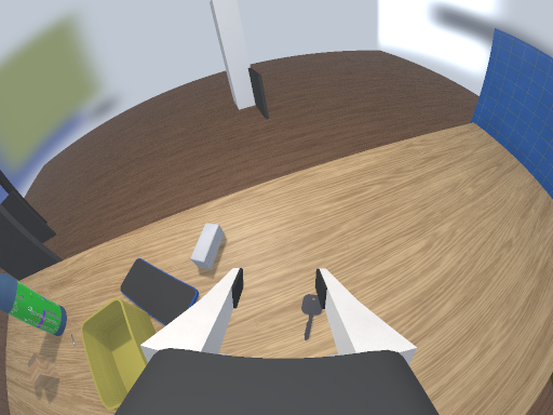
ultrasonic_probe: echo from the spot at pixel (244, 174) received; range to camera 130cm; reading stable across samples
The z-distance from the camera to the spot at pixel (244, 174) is 130cm.
